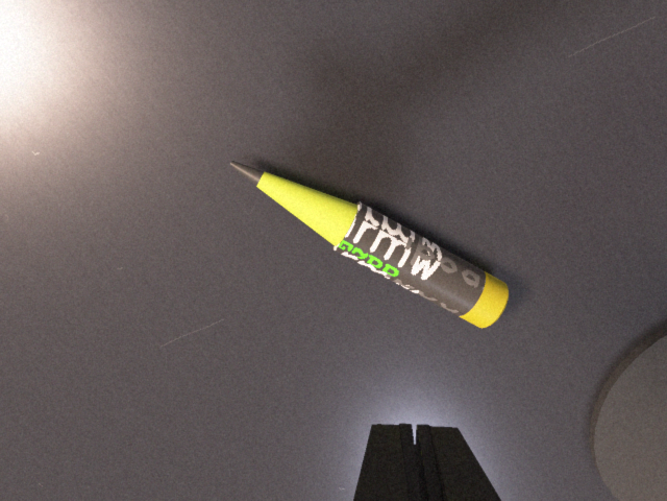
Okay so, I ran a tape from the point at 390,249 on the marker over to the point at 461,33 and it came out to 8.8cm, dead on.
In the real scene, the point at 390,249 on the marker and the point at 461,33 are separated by 8.8cm, point to point.
